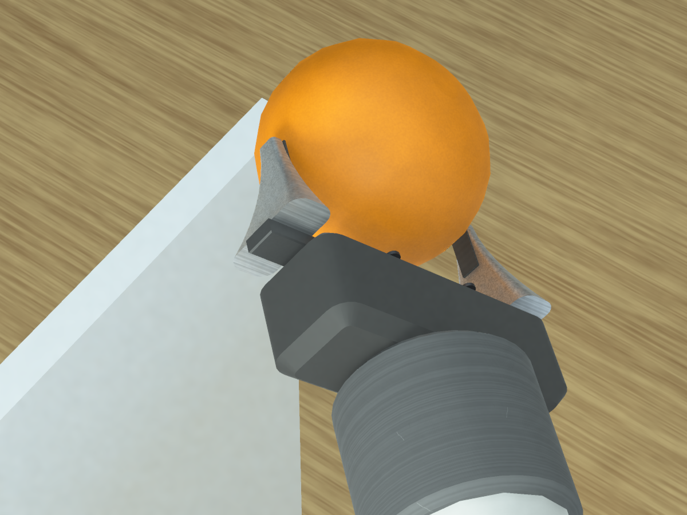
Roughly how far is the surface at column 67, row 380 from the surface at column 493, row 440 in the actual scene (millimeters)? The straight-line distance between the surface at column 67, row 380 and the surface at column 493, row 440 is 355 millimetres.
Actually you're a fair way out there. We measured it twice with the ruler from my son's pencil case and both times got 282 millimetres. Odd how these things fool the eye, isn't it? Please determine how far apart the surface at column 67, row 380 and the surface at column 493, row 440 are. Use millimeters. The 3D distance between the surface at column 67, row 380 and the surface at column 493, row 440 comes to 282 millimetres.
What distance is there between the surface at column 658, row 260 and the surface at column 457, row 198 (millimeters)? The segment joining the surface at column 658, row 260 and the surface at column 457, row 198 has a length of 994 millimetres.
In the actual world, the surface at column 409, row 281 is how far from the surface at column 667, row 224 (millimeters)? The 3D distance between the surface at column 409, row 281 and the surface at column 667, row 224 comes to 1055 millimetres.
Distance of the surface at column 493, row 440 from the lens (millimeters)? Along the camera's viewing axis, the surface at column 493, row 440 is 366 millimetres out.
